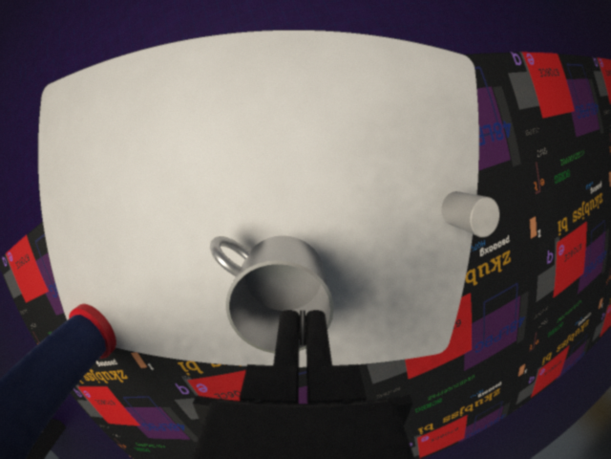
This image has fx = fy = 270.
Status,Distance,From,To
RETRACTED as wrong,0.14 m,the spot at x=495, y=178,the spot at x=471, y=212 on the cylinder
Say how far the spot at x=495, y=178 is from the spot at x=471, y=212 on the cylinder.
0.111 m

